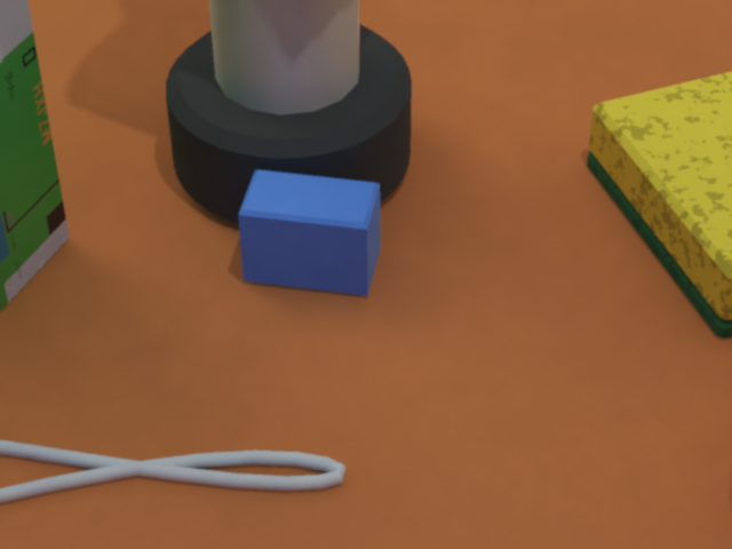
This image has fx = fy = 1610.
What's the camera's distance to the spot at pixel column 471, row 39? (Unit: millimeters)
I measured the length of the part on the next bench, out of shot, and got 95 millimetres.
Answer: 563 millimetres
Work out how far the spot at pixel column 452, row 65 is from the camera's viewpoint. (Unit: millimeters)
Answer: 551 millimetres
